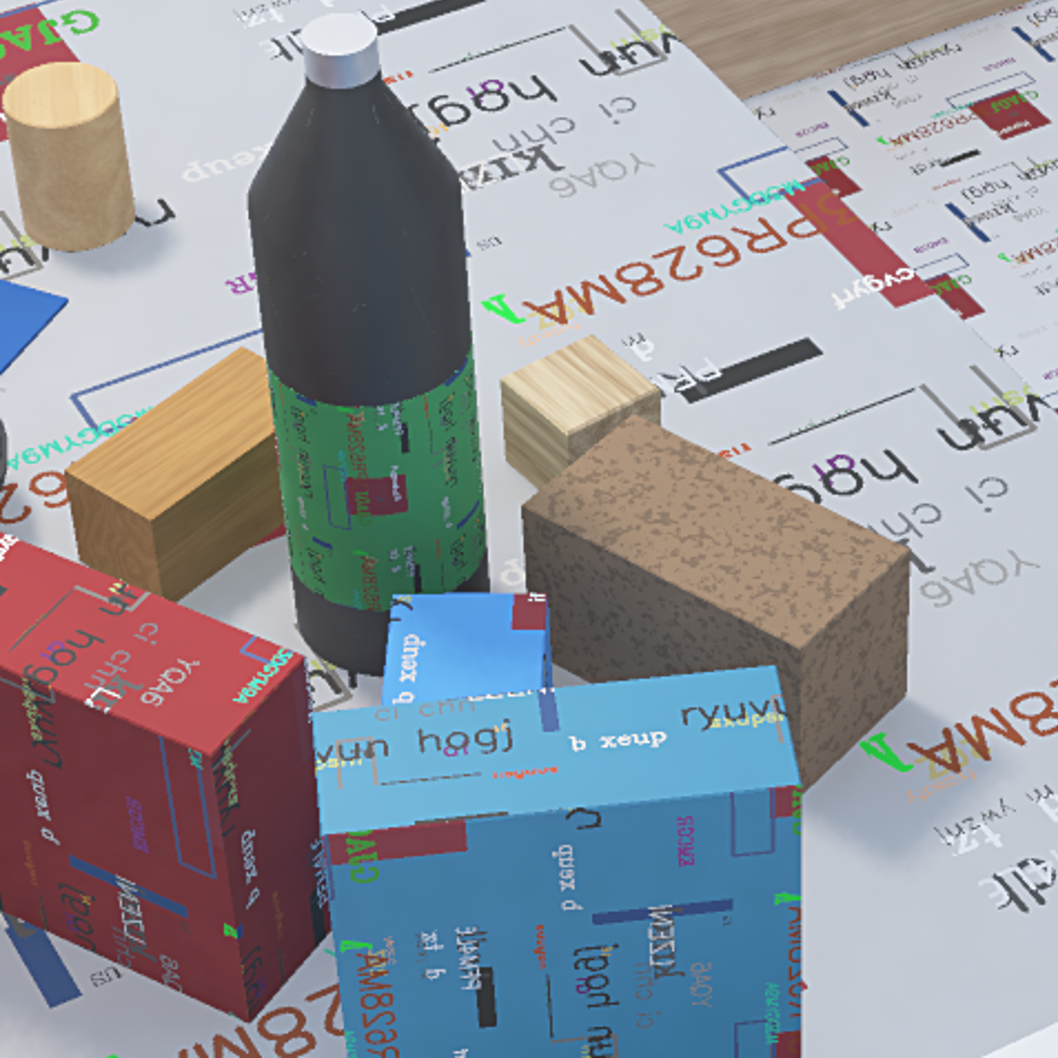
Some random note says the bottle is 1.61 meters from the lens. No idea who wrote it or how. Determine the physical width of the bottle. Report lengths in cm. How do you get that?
Depth ≈ 155.4 cm
Endpoints: (267, 355), (472, 331)
Apparent size = sqrt((472 - 267)^2 + (355 - 331)^2) = 206 px
Focal length ≈ 3720 px
Actual size = depth * apparent size / focal length = 155.4 * 206 / 3720 = 8.6 cm
